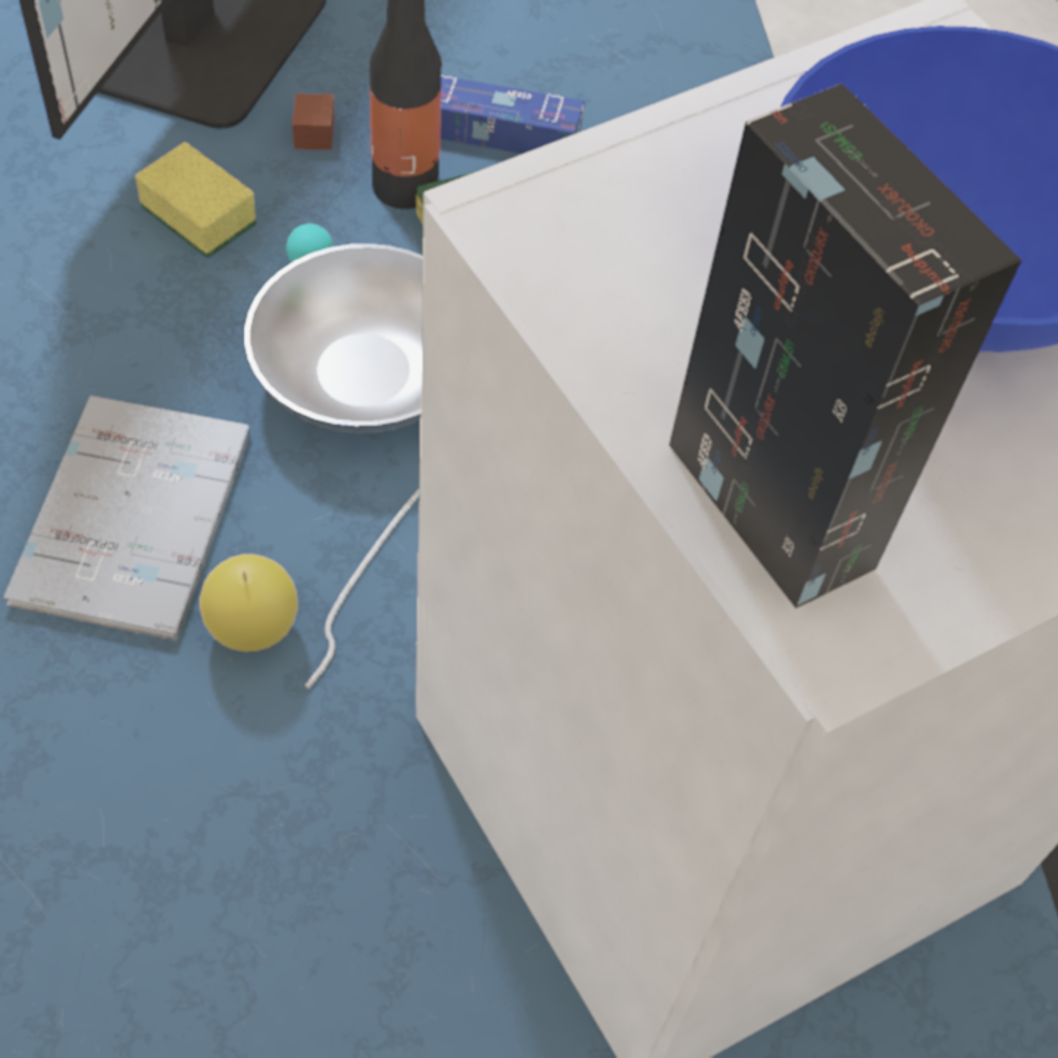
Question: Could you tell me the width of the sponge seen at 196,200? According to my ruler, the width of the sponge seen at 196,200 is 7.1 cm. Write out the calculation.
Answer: Real span = 7.1 cm, as given
No estimate is needed, so the answer is 7.1 cm.
